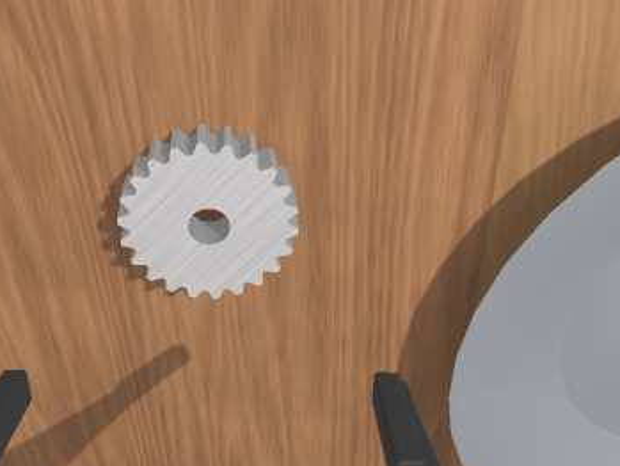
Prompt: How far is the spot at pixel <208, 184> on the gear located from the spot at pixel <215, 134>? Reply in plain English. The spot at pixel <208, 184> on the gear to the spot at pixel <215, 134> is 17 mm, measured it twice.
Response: Measured in 3D, the distance from the spot at pixel <208, 184> on the gear to the spot at pixel <215, 134> is 17 mm.

